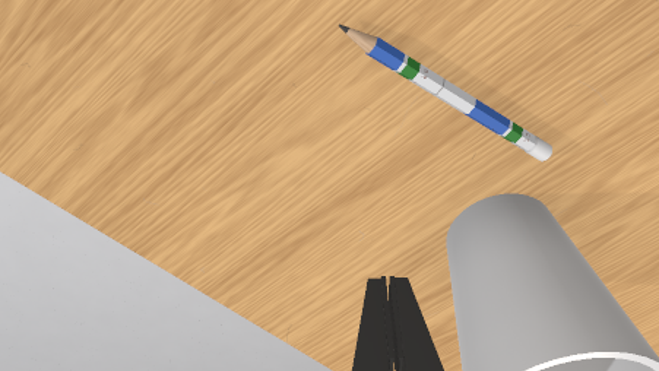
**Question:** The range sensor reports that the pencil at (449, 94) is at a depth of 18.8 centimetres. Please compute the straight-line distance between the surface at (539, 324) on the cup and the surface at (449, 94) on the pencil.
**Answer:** It comes to 7.3 centimetres.

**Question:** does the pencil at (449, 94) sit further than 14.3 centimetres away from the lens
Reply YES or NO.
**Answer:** YES

